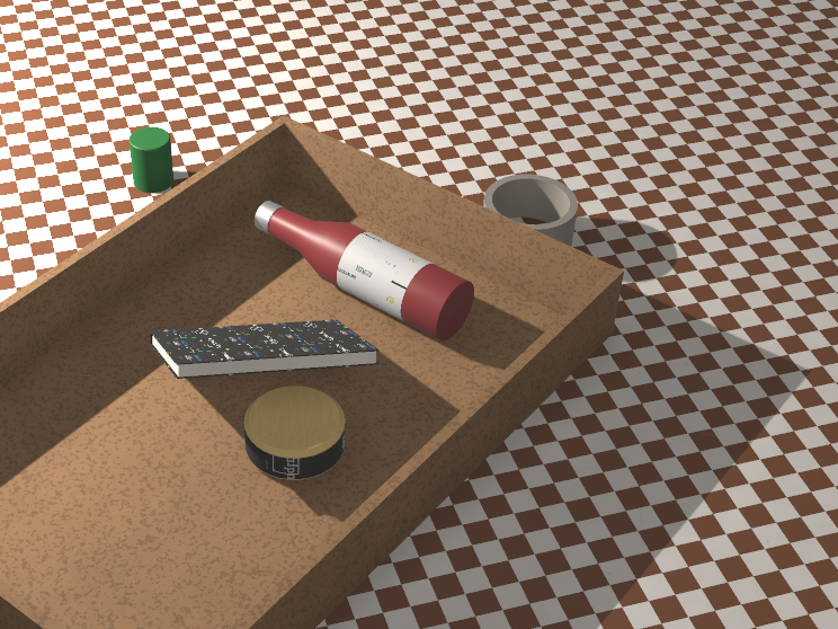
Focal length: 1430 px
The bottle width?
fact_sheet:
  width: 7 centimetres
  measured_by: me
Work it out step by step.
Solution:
Real size ≈ 7.0 cm (from the question)
So the width is 7.0 cm.
